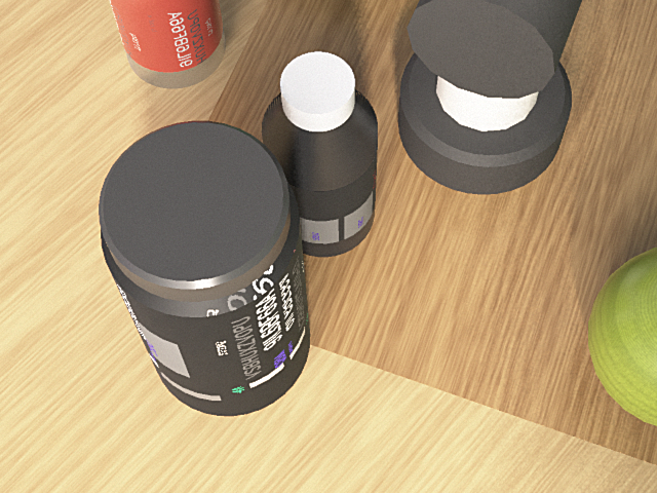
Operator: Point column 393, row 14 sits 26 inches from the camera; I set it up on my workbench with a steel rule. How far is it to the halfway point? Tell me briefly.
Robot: That would be 13 inches.
